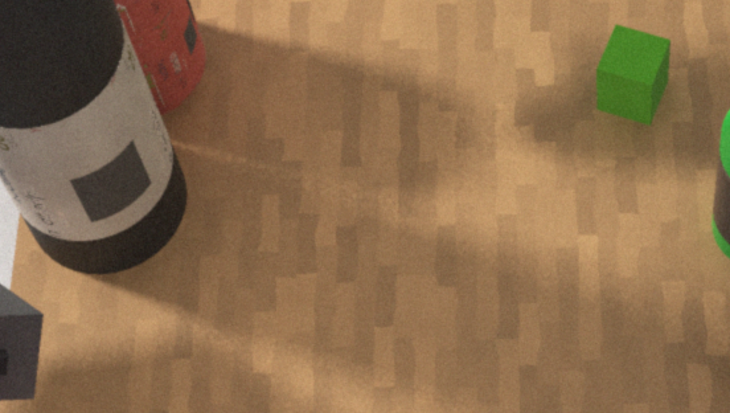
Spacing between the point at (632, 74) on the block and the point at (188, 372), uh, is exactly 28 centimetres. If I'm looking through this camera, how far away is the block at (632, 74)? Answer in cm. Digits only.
99.5
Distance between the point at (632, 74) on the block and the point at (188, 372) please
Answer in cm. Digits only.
28
